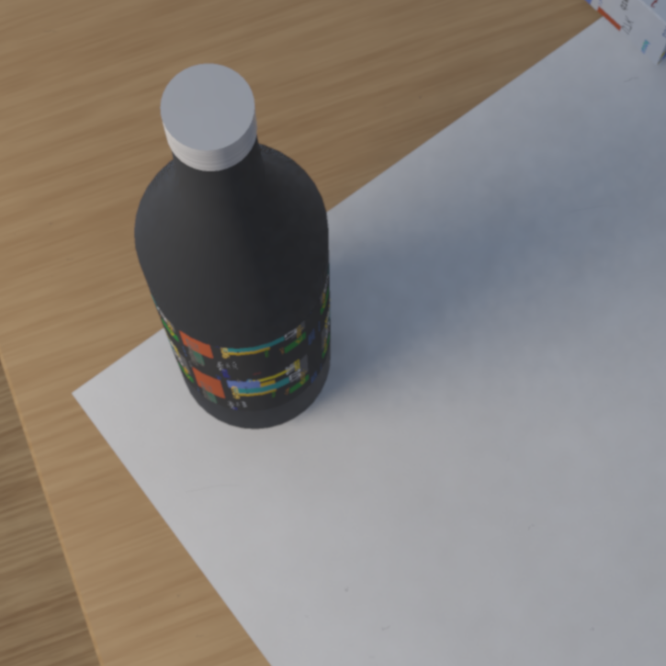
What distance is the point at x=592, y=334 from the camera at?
Its depth is about 0.793 meters.
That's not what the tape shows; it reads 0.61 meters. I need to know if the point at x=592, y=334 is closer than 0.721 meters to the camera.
yes
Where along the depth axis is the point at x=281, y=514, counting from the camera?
The camera is 0.591 meters from the point at x=281, y=514.
